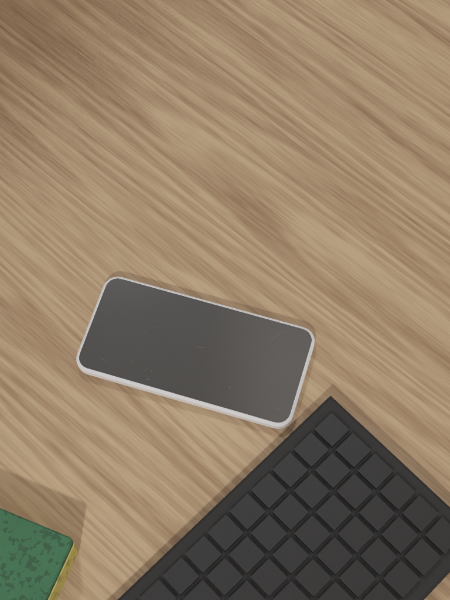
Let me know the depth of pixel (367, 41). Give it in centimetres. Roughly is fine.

87

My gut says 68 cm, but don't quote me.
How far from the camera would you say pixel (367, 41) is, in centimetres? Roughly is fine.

87

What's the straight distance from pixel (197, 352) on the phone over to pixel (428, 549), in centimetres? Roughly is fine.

20

